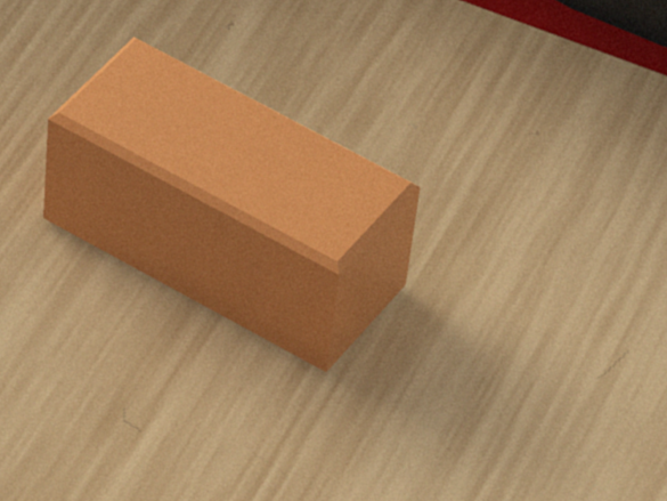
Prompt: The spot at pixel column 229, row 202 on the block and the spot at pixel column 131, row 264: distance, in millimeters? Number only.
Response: 26

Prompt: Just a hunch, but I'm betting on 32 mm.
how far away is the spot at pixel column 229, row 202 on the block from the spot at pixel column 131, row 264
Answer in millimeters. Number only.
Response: 26

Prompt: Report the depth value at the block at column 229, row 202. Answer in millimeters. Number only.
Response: 567

